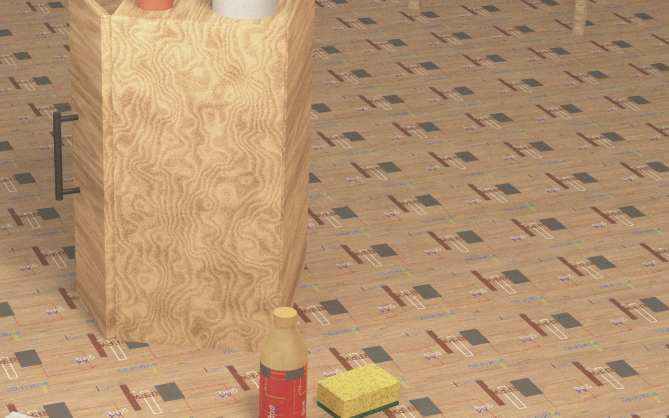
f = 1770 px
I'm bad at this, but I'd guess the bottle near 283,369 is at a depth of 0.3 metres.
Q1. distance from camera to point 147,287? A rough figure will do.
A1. 2.5 metres

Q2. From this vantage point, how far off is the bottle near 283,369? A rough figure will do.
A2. 2.2 metres

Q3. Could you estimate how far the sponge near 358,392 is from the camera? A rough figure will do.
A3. 2.3 metres

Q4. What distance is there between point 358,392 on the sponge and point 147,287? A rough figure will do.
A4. 0.4 metres

